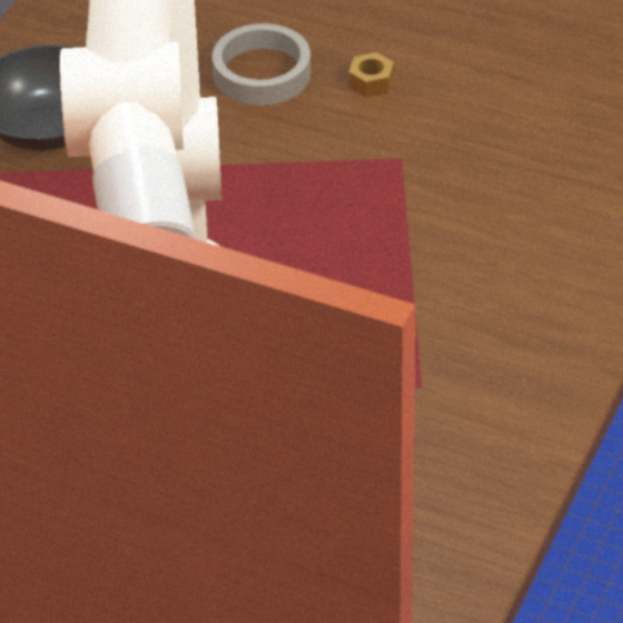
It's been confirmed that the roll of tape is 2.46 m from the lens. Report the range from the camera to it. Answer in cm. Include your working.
Distance from the camera ≈ 246.0 cm (your figure)
Answer: 246.0 cm
